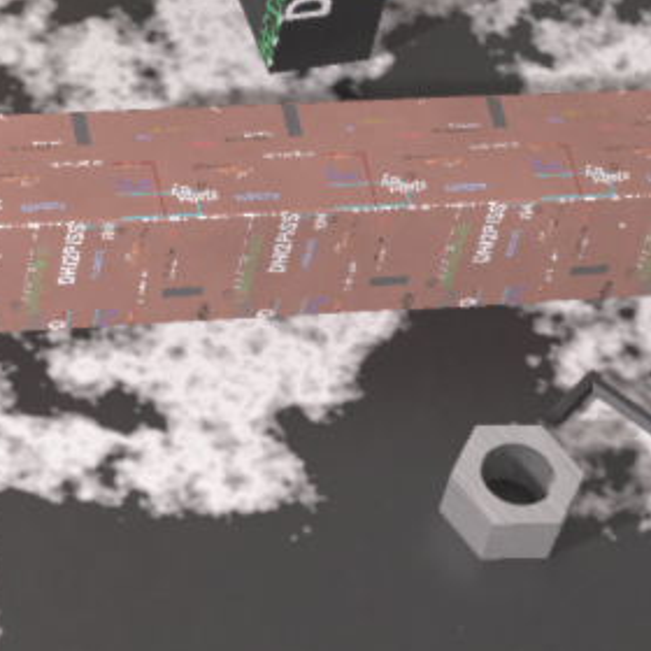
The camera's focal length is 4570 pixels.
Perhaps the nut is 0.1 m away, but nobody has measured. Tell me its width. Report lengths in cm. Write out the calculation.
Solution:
Distance from the camera ≈ 122.4 cm
Edges: (457, 467), (567, 518)
Size in the image = sqrt((567 - 457)^2 + (518 - 467)^2) = 121 px
True size = distance from the camera * size in the image / focal length = 122.4 * 121 / 4570 = 3.2 cm
